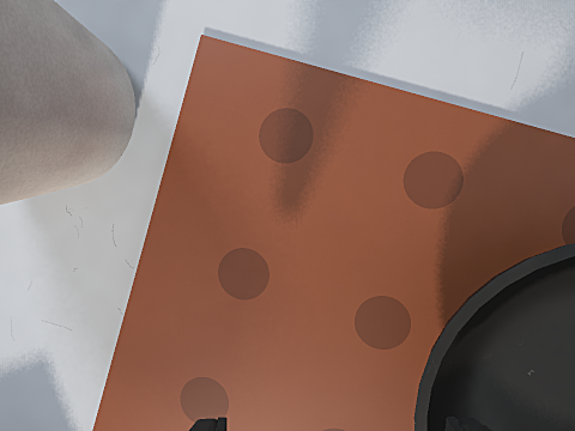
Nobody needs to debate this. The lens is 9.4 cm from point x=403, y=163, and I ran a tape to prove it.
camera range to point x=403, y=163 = 9.4 cm.
